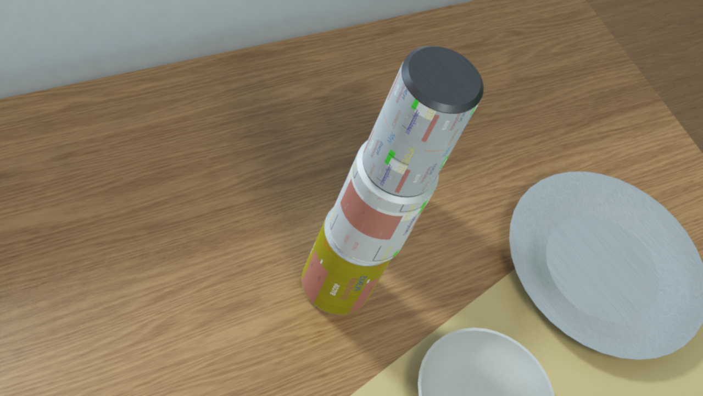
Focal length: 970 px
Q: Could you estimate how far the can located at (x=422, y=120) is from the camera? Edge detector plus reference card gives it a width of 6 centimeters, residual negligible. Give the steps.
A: Real size ≈ 6.0 cm (given)
Edge pixels: (385, 101), (456, 142)
Size in pixels = √((456 − 385)² + (142 − 101)²) = 82 px
Distance from the camera = focal length × real size ÷ size in pixels = 970 × 6.0 ÷ 82 = 71.0 cm
